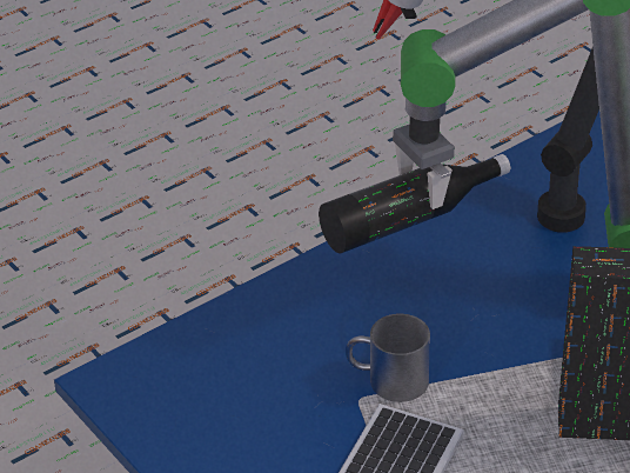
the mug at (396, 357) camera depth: 2.52m
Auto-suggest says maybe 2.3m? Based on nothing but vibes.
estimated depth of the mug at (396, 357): 2.52m
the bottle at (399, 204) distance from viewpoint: 2.54m
